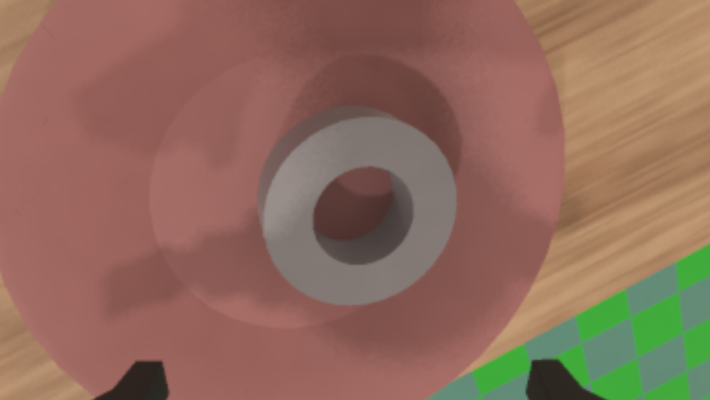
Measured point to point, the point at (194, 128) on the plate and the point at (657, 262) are 203mm apart.
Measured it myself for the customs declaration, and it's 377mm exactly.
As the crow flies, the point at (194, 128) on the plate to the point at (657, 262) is 377mm.
